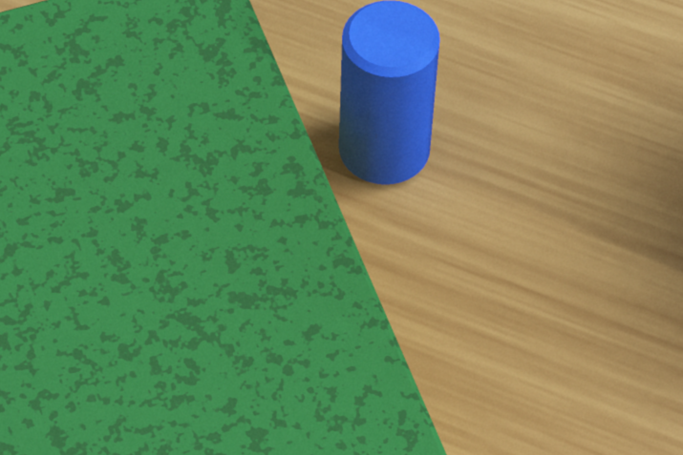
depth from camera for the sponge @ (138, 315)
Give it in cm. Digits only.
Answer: 35.3
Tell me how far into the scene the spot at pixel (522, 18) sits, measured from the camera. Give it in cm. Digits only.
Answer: 41.9
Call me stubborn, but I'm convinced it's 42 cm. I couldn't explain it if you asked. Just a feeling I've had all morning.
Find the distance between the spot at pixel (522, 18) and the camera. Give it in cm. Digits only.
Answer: 41.9
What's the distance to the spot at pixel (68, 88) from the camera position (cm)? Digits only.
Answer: 37.7
